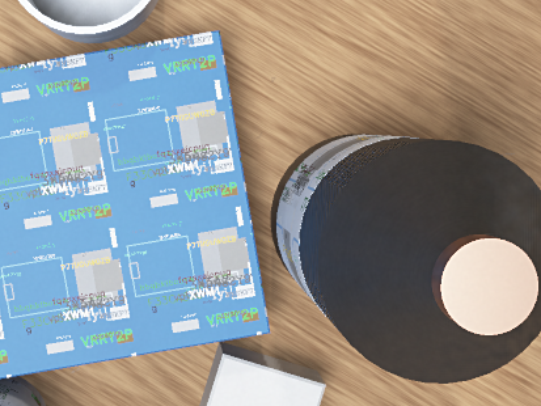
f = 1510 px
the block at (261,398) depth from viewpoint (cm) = 74
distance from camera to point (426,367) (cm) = 53
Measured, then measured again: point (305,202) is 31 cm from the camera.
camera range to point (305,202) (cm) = 31
